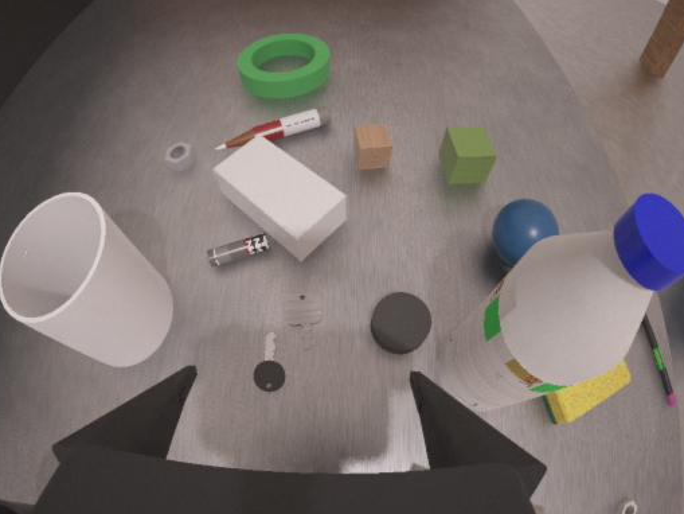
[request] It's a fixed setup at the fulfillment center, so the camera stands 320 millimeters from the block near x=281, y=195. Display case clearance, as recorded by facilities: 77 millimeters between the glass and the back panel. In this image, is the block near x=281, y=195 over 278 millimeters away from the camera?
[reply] Yes
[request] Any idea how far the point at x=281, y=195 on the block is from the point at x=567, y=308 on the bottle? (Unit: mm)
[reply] 245 millimeters
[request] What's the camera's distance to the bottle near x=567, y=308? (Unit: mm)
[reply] 136 millimeters
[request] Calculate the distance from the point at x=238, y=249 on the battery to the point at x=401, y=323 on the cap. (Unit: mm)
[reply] 152 millimeters
